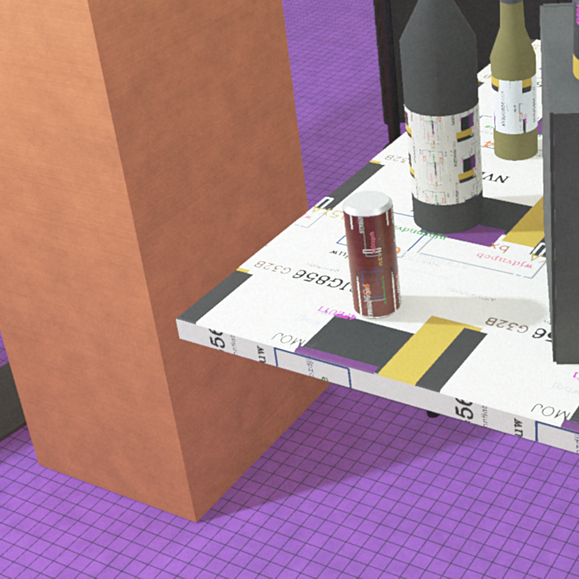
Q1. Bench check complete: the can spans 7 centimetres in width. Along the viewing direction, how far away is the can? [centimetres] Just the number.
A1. 170

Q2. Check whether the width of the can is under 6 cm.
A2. no

